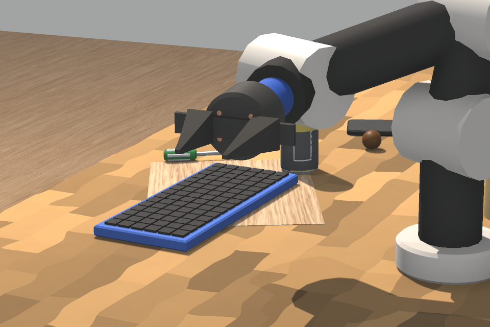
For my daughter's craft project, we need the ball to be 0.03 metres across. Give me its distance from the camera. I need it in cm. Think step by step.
Actual size ≈ 2.8 cm
Endpoints: (365, 146), (378, 133)
Apparent size = √((378 - 365)² + (146 - 133)²) = 18 px
Focal length ≈ 1370 px
Distance = focal length · actual size / apparent size = 1370 · 2.8 / 18 = 213.1 cm
